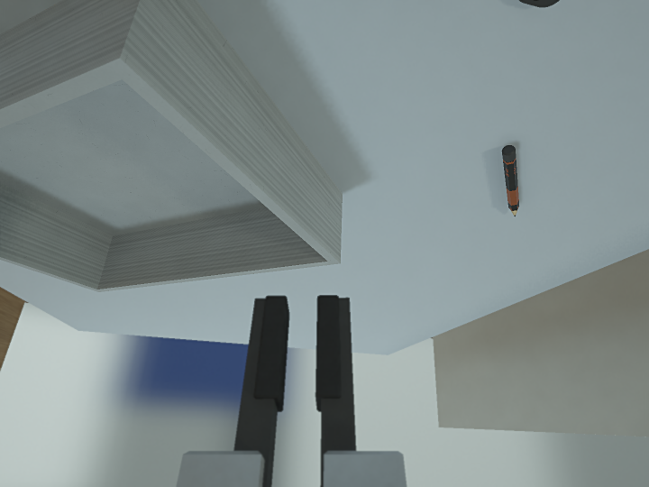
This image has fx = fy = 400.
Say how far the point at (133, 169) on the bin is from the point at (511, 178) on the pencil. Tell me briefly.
273 millimetres

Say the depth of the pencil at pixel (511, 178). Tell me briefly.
About 279 millimetres from the camera.

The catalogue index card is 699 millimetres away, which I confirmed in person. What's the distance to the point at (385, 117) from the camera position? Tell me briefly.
241 millimetres, roughly.

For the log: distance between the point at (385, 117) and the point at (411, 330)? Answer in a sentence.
The distance is about 596 millimetres.

